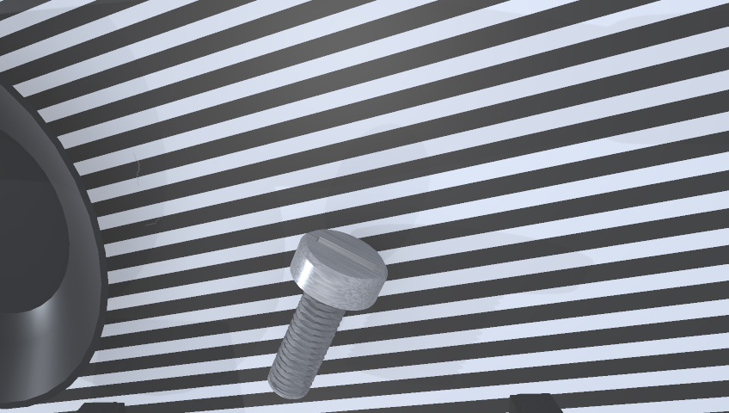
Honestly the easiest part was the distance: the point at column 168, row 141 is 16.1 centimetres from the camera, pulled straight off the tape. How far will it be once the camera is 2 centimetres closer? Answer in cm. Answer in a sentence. That would be 14.1 centimetres.
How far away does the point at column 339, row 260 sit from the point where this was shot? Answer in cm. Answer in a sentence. Seen from the camera, the point at column 339, row 260 lies at a depth of 13.9 centimetres.
